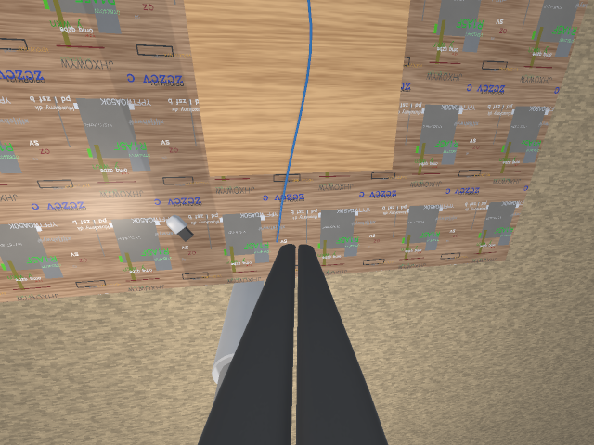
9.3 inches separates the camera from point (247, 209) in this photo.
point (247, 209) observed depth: 9.3 inches
